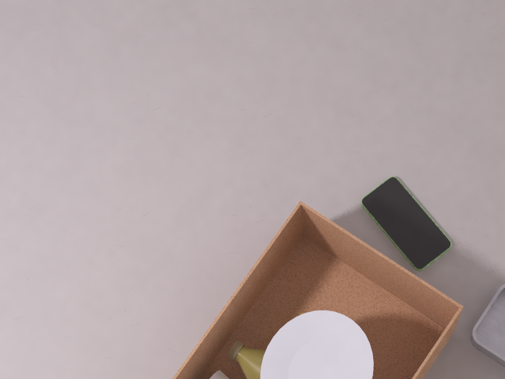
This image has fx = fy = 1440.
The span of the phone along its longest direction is 0.16 meters.
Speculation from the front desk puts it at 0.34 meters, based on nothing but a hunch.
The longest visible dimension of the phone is 0.16 meters.
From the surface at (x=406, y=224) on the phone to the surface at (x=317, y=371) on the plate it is 0.33 meters.
